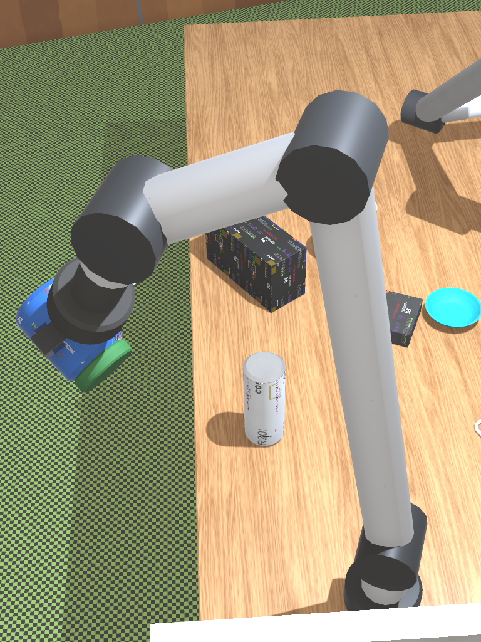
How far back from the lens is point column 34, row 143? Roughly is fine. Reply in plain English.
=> Measured from the camera, point column 34, row 143 is 119 in away.
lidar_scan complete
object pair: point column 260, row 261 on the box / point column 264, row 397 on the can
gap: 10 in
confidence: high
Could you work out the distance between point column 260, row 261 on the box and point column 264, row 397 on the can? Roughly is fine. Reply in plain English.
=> The Euclidean distance from point column 260, row 261 on the box to point column 264, row 397 on the can measures 10 in.
